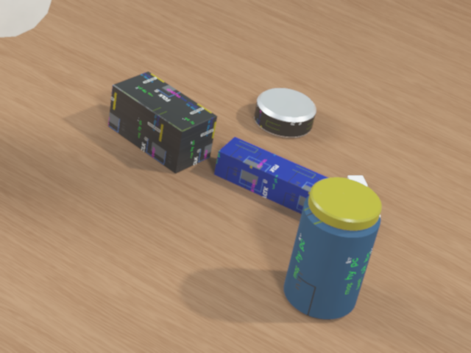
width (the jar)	83 mm.
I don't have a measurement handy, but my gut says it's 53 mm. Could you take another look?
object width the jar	83 mm.
